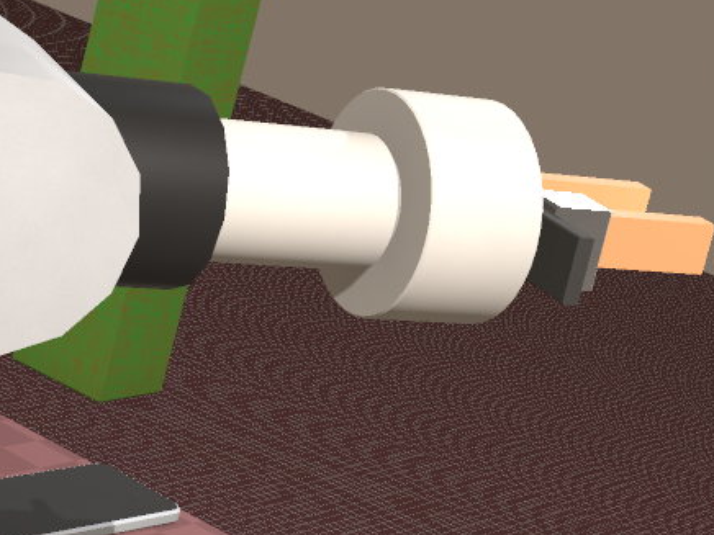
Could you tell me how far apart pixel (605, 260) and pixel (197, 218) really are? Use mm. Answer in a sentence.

It's about 157 millimeters.

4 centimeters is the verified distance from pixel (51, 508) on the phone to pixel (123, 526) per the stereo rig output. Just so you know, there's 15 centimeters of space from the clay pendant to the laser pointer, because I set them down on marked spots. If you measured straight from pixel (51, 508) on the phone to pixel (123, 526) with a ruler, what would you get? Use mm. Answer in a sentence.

I'll go with the given 40 millimeters.

